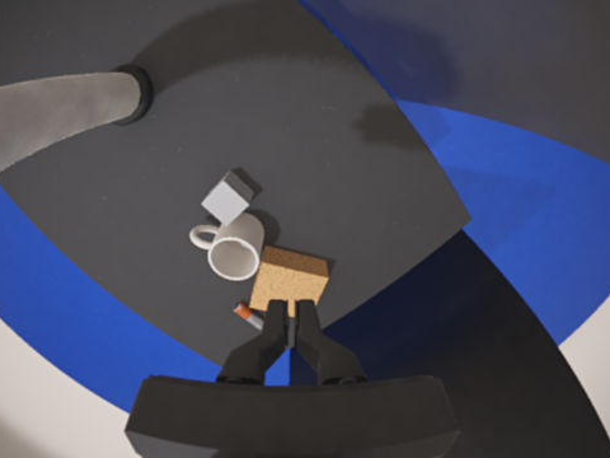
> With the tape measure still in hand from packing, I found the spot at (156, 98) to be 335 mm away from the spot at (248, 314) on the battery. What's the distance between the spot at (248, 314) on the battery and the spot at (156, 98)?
335 mm
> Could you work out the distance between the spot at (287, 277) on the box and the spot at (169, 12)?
around 360 mm
